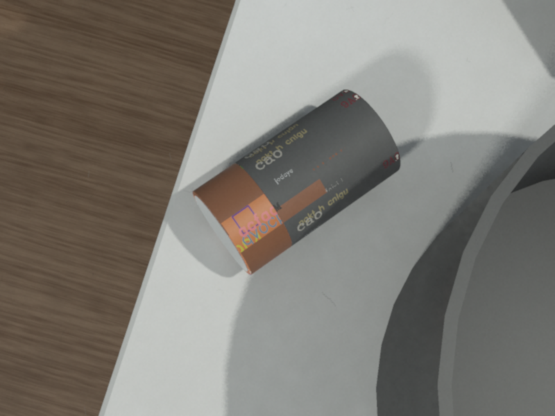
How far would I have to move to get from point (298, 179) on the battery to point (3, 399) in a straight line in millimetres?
936 mm

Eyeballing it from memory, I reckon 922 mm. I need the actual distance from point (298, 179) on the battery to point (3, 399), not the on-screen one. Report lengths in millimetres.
936 mm

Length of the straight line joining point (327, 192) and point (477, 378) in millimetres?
80 mm

